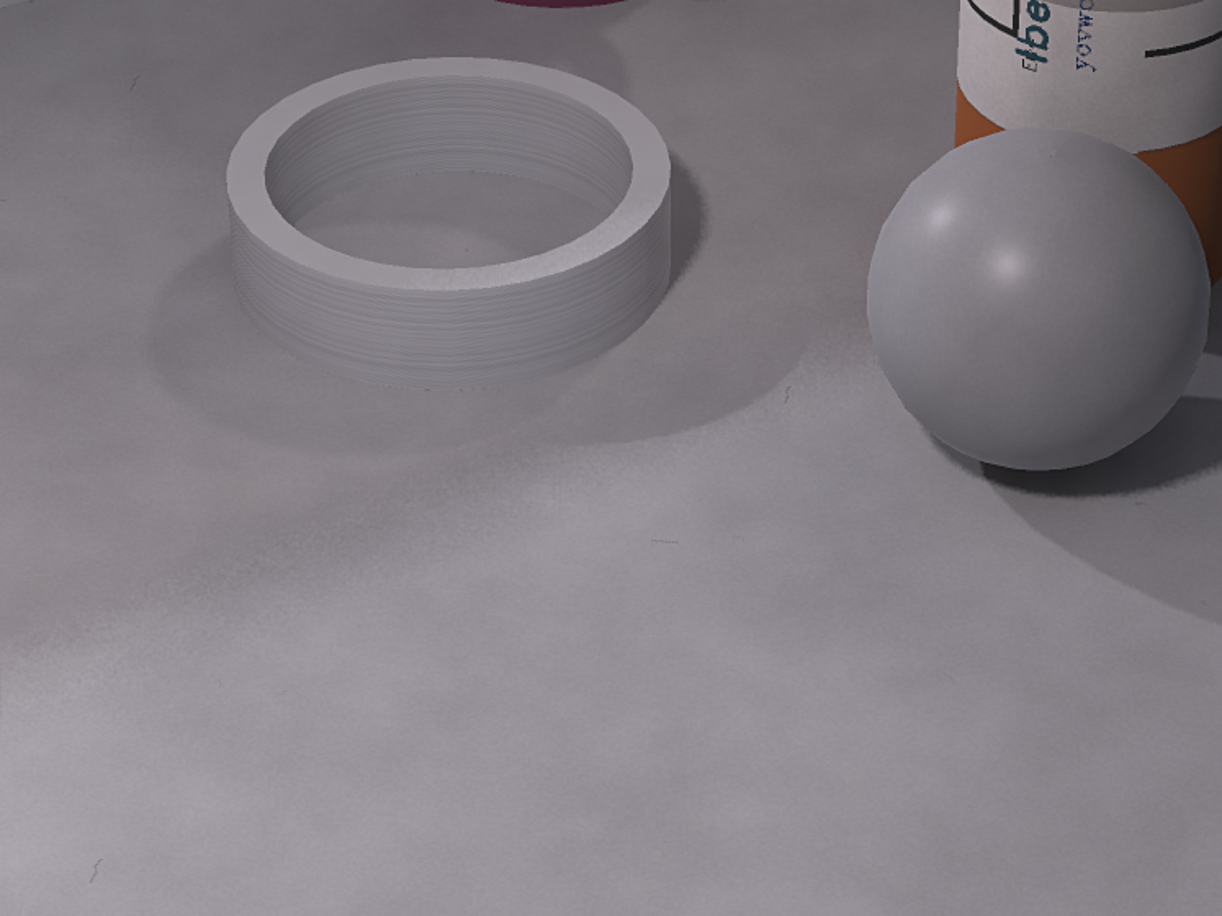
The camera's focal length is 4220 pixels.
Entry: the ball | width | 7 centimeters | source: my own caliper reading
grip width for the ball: 7 centimeters
